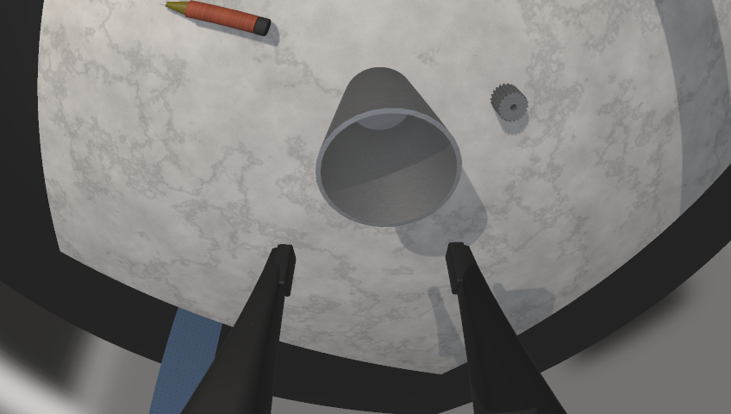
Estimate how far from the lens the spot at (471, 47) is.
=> About 241 mm.
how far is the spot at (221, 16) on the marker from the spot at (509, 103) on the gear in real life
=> My estimate is 243 mm.
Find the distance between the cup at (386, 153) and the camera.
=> It's about 268 mm away.
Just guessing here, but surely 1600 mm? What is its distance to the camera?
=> Around 268 mm.
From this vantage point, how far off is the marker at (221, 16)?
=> 205 mm, roughly.
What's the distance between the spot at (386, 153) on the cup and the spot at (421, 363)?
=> Close to 594 mm.
